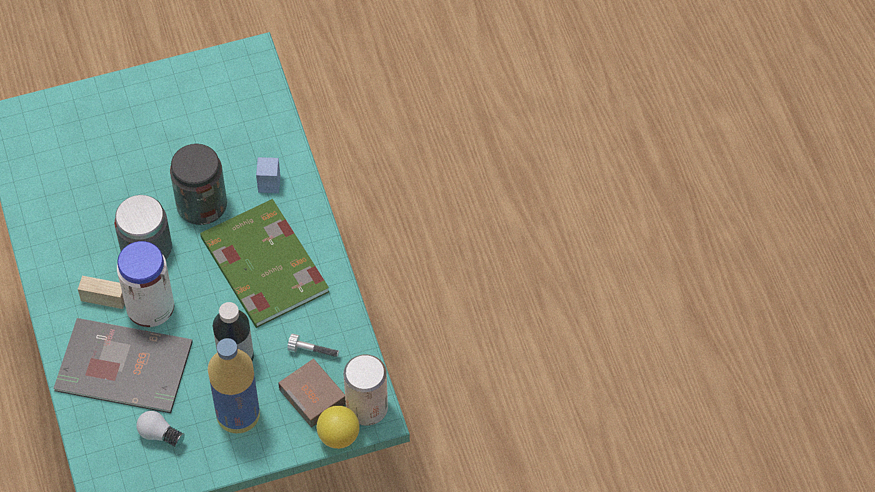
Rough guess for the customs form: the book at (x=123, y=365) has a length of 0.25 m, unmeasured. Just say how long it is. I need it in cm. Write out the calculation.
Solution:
Depth: about 364.3 cm
Edge pixels: (65, 354), (181, 376)
Apparent size = sqrt((181 - 65)^2 + (376 - 354)^2) = 118 px
Focal length: about 2290 px
True size = depth * apparent size / focal length = 364.3 * 118 / 2290 = 18.8 cm
